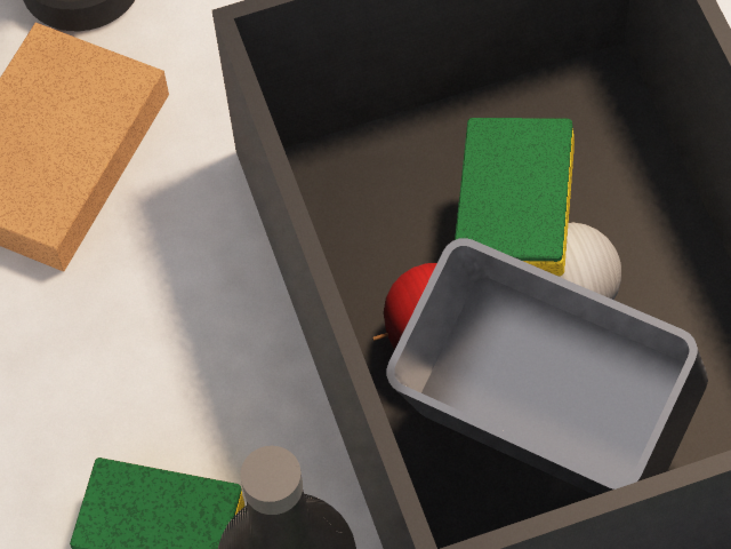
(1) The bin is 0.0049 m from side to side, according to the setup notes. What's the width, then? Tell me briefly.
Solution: About 0.12 m, going by the photo. Is 0.0049 m a typo?
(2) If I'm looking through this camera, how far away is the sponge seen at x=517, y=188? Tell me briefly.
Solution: Roughly 1.37 m.
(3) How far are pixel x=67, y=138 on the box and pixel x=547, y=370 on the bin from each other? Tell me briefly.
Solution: Roughly 0.38 m in a straight line.
